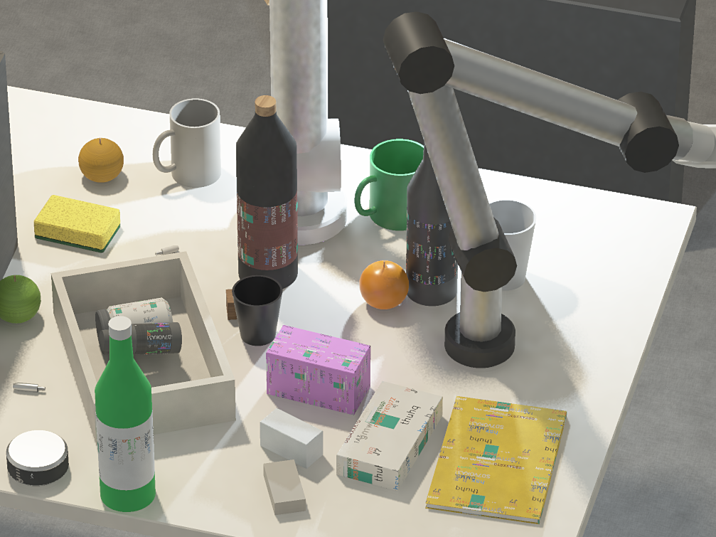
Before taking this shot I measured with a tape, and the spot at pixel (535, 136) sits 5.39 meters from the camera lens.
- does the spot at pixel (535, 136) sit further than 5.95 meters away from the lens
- no
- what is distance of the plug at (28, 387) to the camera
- 4.19 meters
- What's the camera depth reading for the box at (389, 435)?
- 4.09 meters
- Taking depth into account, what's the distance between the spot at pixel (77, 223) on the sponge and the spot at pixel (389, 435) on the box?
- 0.53 meters
